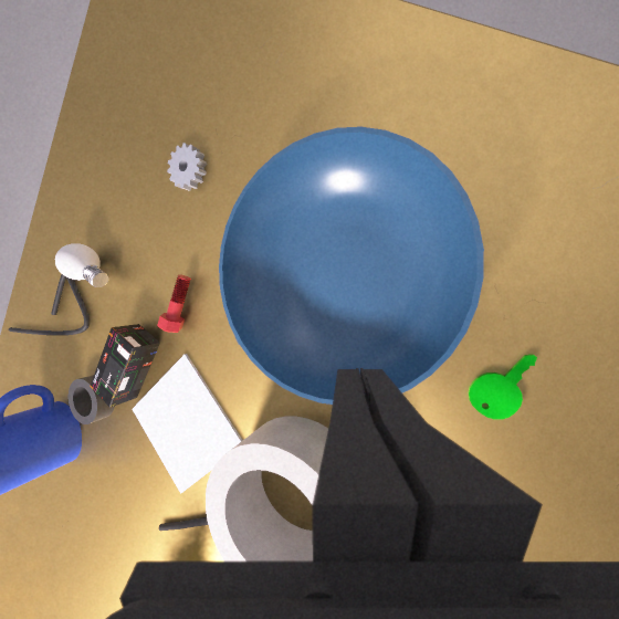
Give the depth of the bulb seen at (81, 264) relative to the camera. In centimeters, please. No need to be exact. The camera is 30 centimeters from the bulb seen at (81, 264).
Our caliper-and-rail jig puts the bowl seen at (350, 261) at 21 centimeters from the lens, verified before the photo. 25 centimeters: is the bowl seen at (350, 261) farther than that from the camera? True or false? False.
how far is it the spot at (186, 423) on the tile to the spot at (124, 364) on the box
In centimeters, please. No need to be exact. Straight line: 8 centimeters.
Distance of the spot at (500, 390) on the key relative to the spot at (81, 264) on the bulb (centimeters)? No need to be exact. It comes to 36 centimeters.
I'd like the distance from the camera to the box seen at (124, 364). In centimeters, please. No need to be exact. It's 27 centimeters away.
